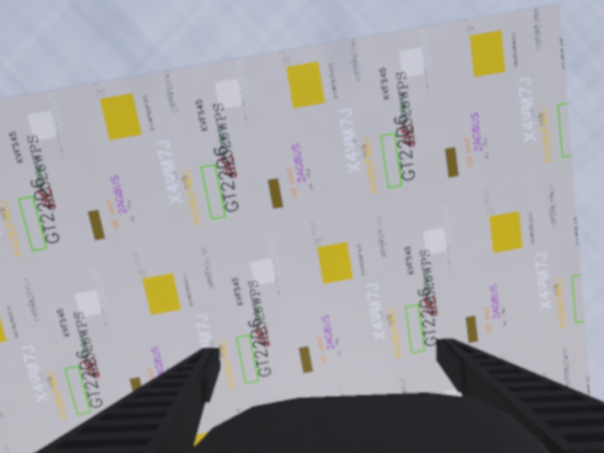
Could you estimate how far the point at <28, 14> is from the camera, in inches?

8.7 inches.

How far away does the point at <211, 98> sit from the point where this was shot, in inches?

9.1 inches.

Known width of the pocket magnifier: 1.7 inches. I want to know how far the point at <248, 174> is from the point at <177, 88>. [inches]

1.9 inches.

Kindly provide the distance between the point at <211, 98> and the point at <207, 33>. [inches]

1.1 inches.

